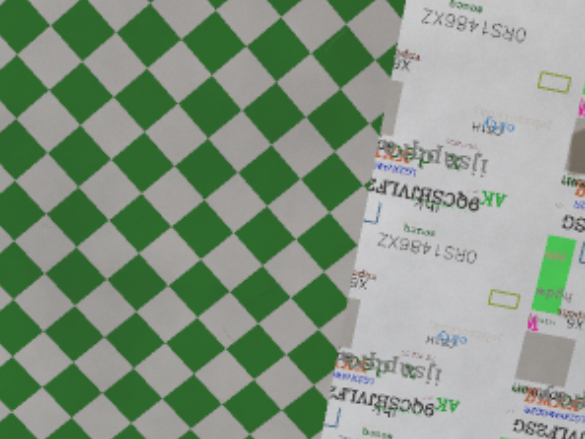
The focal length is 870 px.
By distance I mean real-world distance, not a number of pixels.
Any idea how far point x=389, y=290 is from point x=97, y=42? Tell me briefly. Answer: Approximately 5.8 inches.
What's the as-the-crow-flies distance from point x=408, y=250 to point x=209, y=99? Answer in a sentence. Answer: I'd say 3.8 inches.
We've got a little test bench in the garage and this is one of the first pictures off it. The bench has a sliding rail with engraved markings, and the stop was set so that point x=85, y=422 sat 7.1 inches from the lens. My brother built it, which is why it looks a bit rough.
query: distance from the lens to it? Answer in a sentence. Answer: You said it's 7.1 inches.
